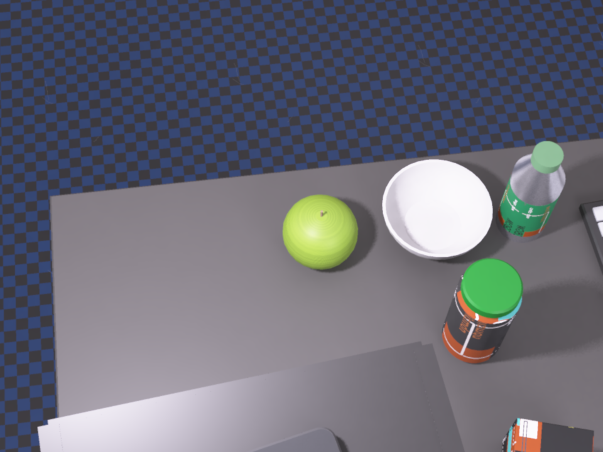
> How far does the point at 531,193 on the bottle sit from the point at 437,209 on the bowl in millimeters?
134 mm or so.
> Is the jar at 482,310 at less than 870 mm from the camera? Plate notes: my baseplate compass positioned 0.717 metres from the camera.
No
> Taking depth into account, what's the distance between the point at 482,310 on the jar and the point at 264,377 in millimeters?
Around 323 mm, point to point.
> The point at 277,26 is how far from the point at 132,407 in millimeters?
I'd say 1699 mm.
